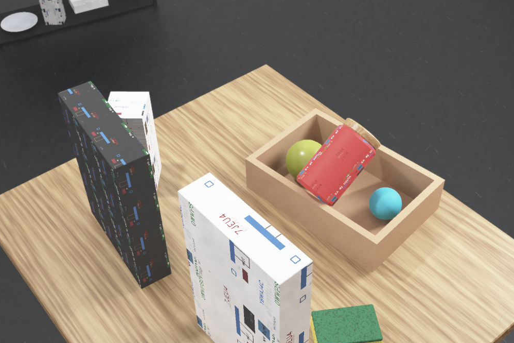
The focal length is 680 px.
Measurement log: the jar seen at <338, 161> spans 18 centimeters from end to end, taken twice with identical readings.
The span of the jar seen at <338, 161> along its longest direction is 18 centimeters.
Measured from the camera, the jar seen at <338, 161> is 147.2 centimeters away.
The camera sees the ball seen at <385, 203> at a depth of 152.9 centimeters.
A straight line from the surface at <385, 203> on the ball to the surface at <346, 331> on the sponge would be 33.9 centimeters long.
